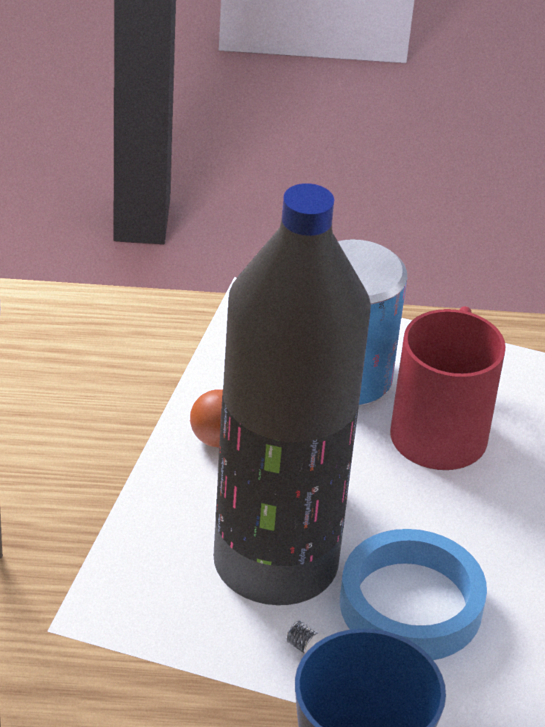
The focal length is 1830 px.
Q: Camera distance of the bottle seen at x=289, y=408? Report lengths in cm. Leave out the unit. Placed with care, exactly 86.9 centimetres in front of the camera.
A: 86.9
